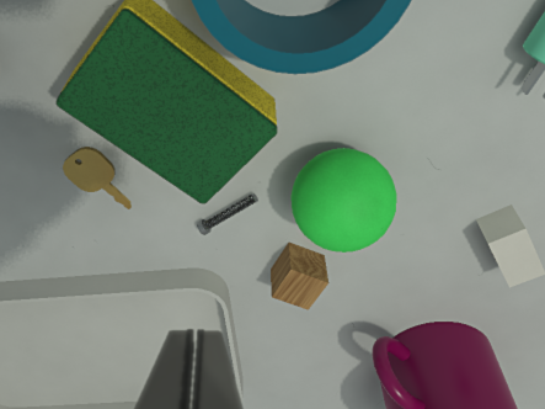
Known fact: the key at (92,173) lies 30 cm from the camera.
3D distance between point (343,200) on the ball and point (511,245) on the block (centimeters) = 10.5
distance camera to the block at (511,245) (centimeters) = 31.4
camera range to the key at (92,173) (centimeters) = 30
